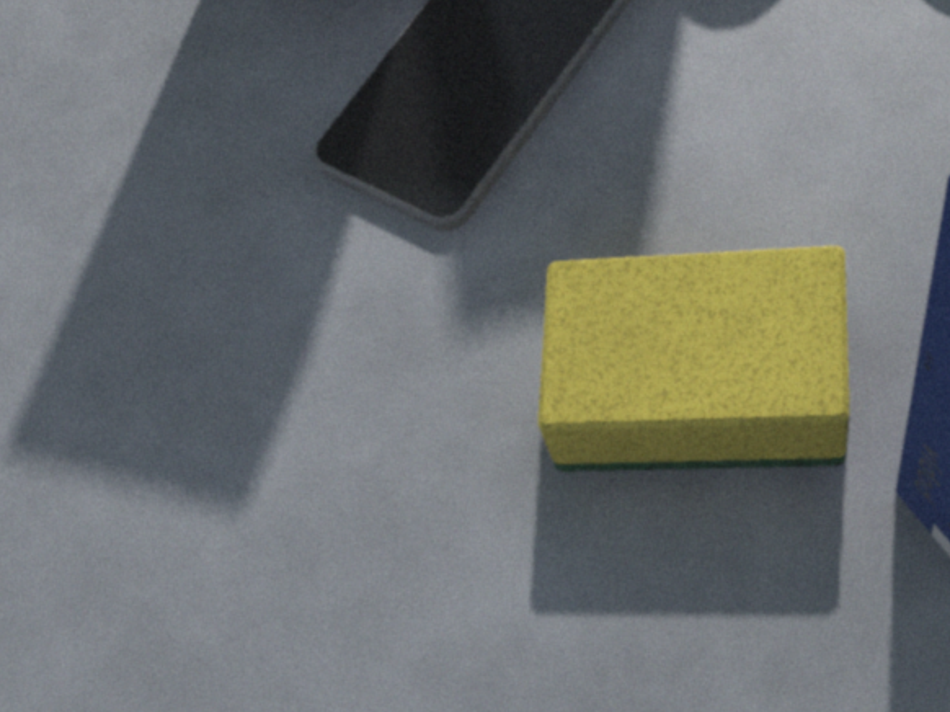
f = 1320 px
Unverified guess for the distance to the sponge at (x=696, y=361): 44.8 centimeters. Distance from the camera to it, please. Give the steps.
True span ≈ 9.8 cm
Opposite edges: (543, 361), (848, 355)
Span in the image = sqrt((848 - 543)^2 + (361 - 355)^2) = 305 px
Distance from the camera = focal length * true span / span in the image = 1320 * 9.8 / 305 = 42.4 cm
